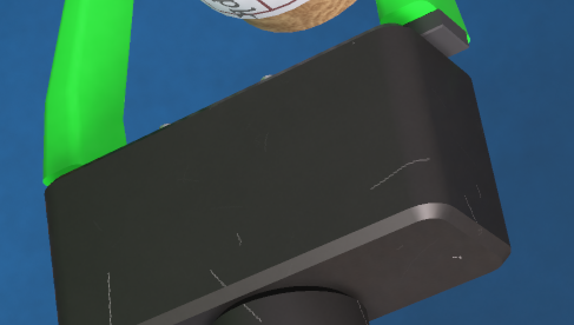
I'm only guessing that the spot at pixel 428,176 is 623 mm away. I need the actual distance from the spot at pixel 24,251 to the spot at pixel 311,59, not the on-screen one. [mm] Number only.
1043
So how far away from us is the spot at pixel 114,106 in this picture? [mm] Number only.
586
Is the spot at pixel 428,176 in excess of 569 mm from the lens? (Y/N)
N
